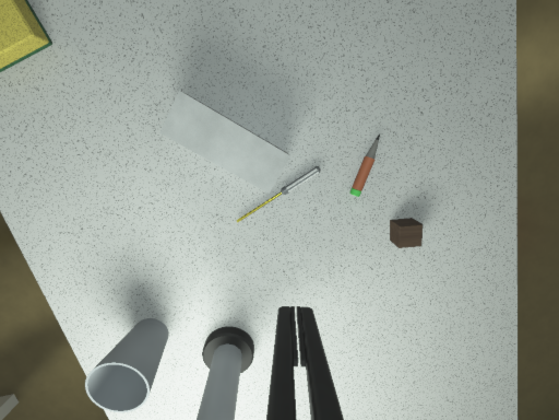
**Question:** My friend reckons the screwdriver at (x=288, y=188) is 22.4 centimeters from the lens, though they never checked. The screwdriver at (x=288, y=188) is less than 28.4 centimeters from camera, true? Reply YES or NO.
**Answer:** NO

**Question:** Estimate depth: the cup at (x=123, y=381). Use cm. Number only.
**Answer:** 42

